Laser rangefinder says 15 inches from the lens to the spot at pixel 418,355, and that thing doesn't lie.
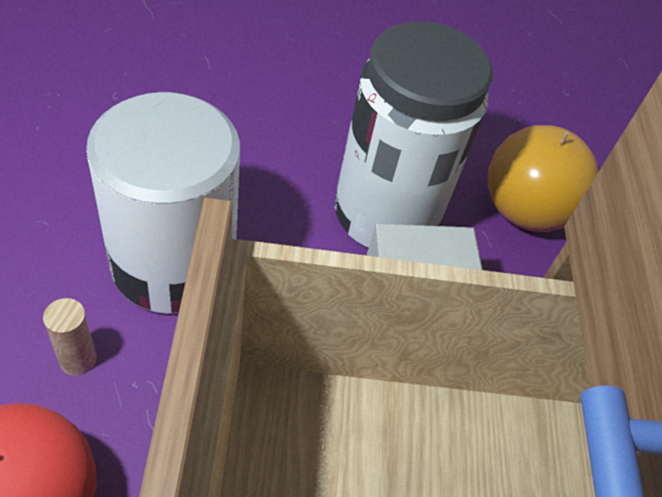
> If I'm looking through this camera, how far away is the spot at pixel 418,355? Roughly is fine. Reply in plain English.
You said it's 15 inches.
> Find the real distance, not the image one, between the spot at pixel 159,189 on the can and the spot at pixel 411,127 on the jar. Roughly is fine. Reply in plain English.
I get 5 inches.
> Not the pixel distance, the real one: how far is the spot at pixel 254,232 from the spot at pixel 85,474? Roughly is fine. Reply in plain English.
I get 7 inches.
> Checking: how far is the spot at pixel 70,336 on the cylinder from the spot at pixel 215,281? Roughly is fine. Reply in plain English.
5 inches
